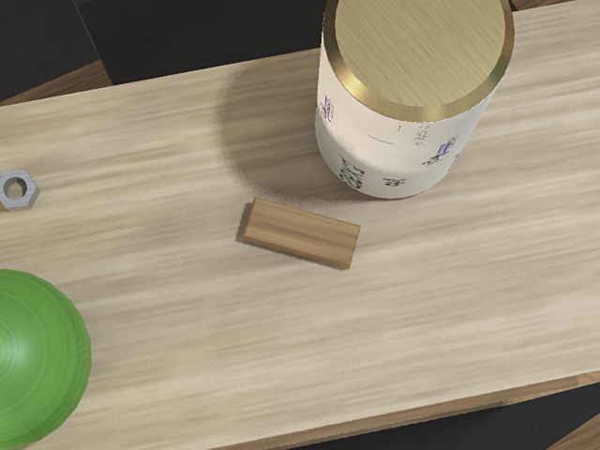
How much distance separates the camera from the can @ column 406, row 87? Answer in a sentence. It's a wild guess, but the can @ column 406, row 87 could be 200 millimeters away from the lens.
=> The distance between the lens and the can @ column 406, row 87 is 379 millimeters.
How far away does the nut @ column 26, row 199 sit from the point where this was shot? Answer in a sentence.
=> The z-distance from the camera to the nut @ column 26, row 199 is 486 millimeters.
